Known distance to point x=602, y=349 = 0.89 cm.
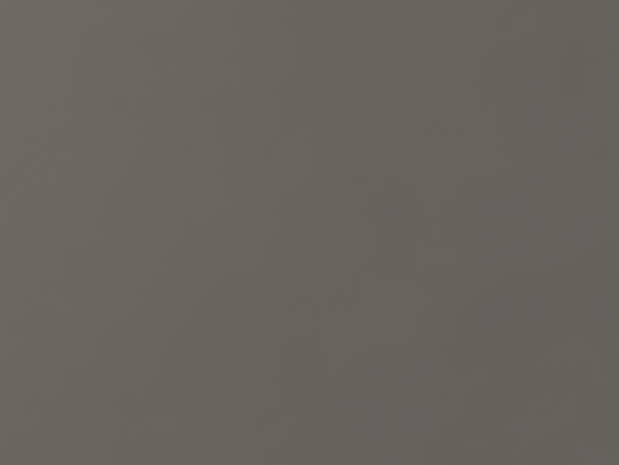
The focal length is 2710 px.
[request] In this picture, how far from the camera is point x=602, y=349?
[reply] It looks closer to 0.886 metres, so I'd double-check that 0.89 cm.
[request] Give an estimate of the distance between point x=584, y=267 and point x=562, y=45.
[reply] Around 0.095 metres.
